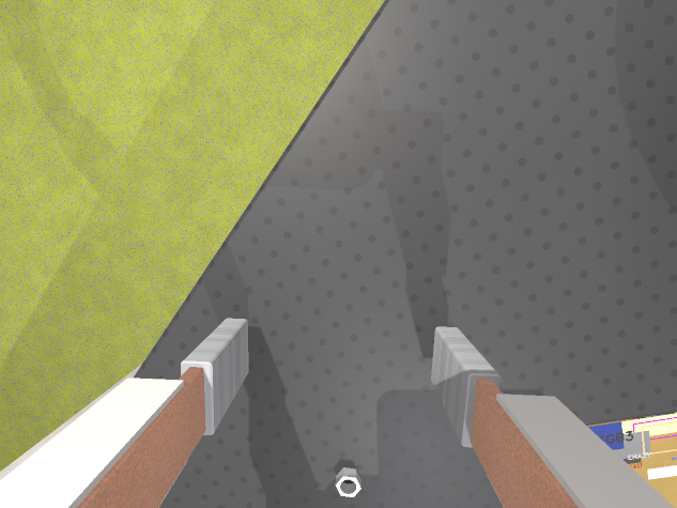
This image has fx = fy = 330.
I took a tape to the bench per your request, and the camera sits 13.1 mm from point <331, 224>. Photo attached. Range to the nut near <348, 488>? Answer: About 14.6 centimetres.
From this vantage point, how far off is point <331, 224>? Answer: That 13.1 mm doesn't fit this picture. I'd estimate 13.1 centimetres.
